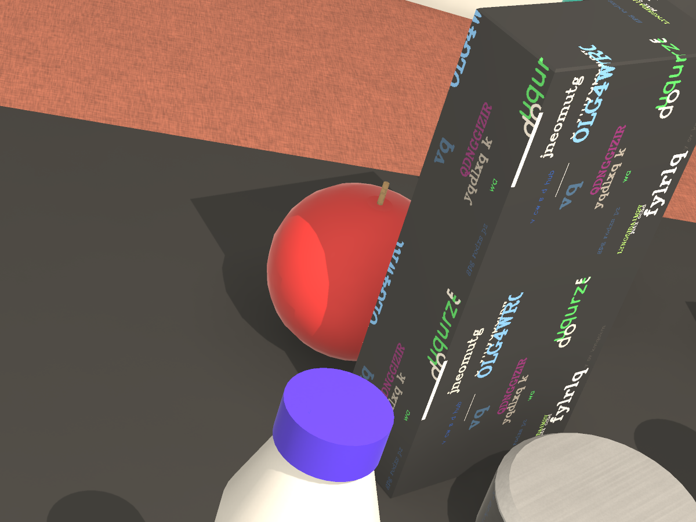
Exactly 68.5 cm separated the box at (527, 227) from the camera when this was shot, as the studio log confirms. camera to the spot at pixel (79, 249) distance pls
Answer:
about 87.7 cm
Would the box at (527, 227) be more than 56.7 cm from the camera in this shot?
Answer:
yes
